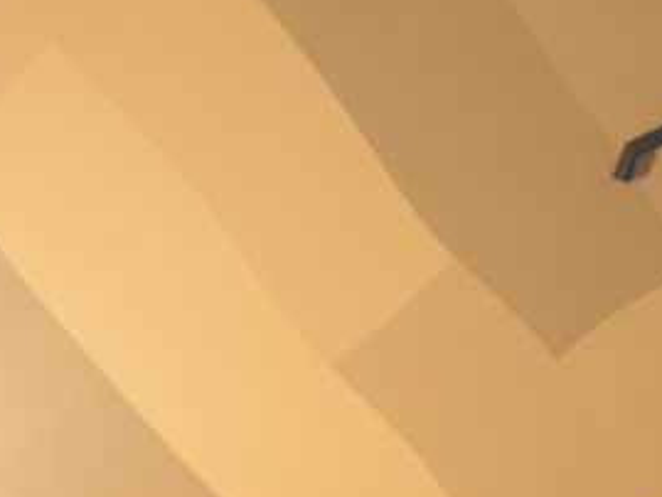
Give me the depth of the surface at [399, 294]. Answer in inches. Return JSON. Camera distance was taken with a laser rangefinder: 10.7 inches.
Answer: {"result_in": 10.7}
